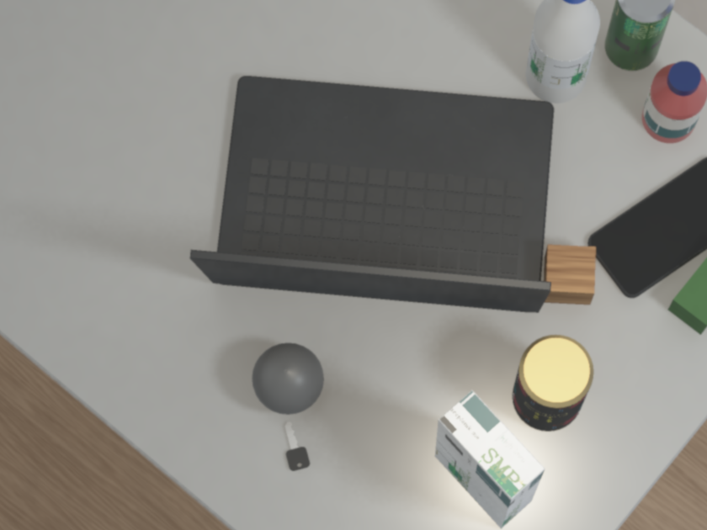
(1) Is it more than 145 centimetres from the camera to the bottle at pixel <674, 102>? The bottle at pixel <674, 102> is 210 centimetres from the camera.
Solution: yes
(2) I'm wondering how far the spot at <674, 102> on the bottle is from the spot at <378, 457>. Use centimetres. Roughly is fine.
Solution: ~48 centimetres
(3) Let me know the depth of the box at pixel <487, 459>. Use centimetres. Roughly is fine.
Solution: ~190 centimetres
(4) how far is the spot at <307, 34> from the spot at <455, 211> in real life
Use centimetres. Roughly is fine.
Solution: ~26 centimetres
